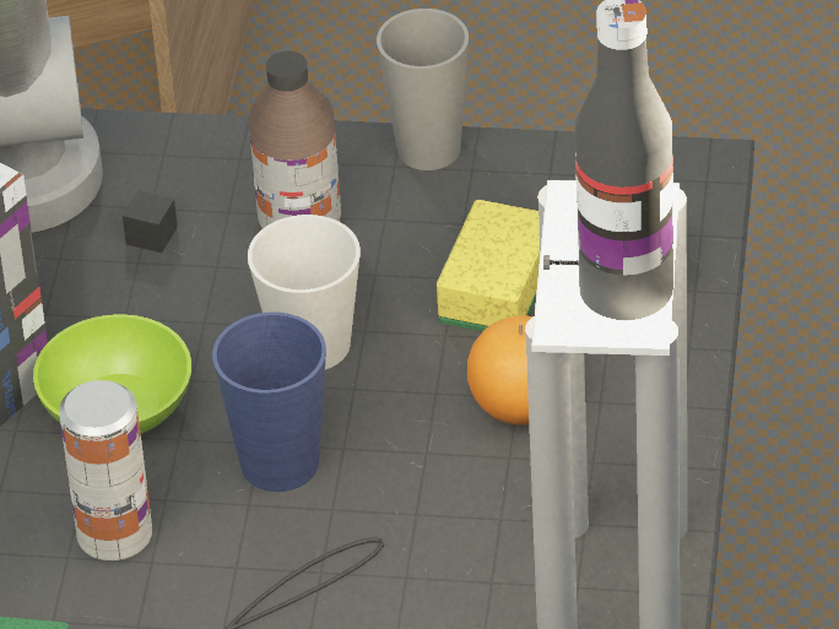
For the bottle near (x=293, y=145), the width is 6 centimeters.
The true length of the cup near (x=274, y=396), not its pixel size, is 13 centimeters.
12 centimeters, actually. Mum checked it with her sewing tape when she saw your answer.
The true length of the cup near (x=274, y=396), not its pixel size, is 12 centimeters.
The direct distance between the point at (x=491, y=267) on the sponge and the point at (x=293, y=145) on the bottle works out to 16 centimeters.
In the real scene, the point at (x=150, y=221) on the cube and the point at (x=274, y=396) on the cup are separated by 28 centimeters, point to point.
